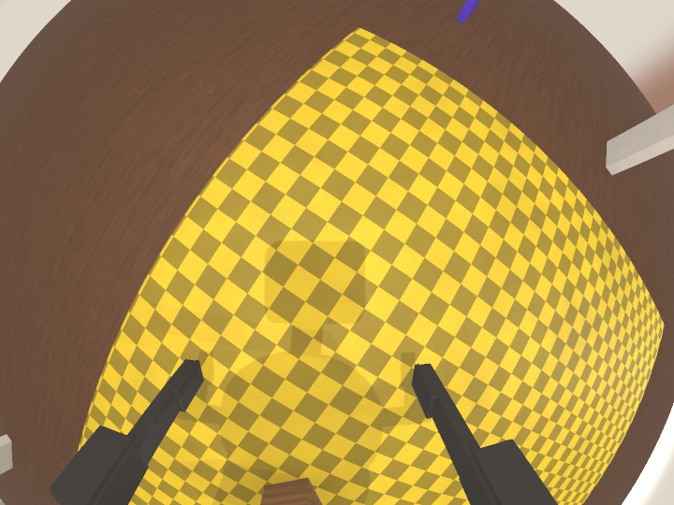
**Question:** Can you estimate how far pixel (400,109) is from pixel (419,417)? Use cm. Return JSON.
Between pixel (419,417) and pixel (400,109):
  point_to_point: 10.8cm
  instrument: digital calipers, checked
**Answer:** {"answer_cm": 10.8}

